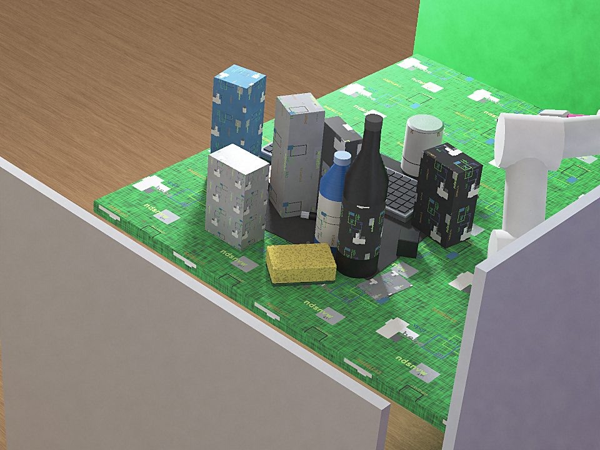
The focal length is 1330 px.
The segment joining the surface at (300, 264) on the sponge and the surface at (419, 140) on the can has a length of 0.44 meters.
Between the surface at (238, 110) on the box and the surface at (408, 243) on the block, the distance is 0.42 meters.
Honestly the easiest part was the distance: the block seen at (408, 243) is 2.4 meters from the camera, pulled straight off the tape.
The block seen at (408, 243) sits 2.4 meters from the camera.
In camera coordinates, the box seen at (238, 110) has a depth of 2.52 meters.
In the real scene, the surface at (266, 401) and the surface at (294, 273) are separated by 0.37 meters, point to point.
